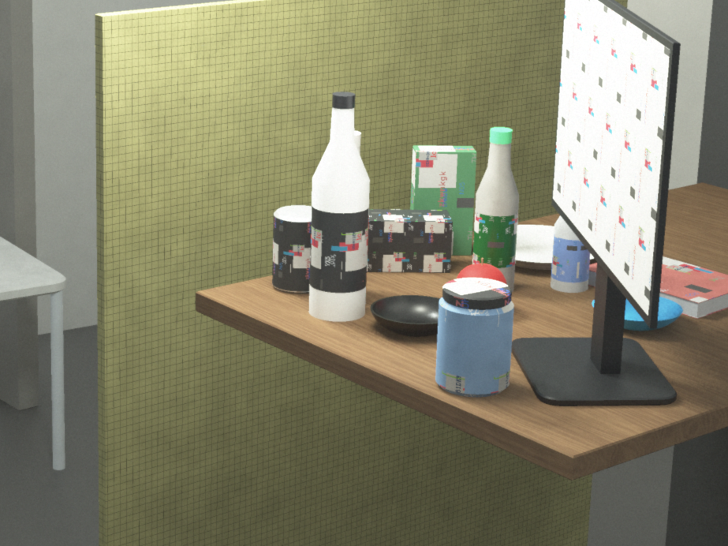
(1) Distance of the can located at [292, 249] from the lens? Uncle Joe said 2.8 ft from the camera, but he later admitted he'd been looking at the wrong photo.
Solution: 8.4 ft
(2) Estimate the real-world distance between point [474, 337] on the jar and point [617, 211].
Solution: 0.7 ft
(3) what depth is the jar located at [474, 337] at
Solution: 7.2 ft
